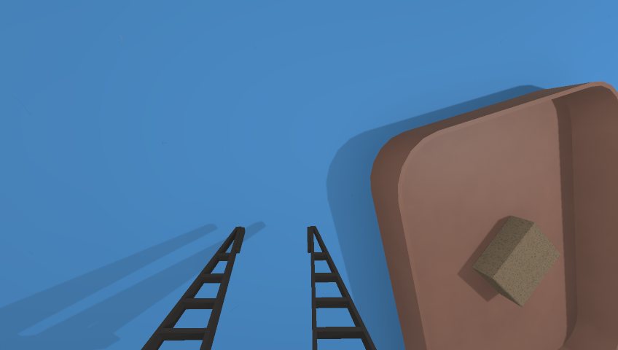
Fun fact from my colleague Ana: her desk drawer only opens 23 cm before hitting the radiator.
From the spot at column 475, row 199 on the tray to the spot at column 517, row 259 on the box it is 6 cm.
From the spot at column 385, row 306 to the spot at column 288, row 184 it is 13.8 cm.
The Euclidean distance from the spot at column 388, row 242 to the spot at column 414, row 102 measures 10.9 cm.
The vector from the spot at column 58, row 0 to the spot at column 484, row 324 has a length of 40 cm.
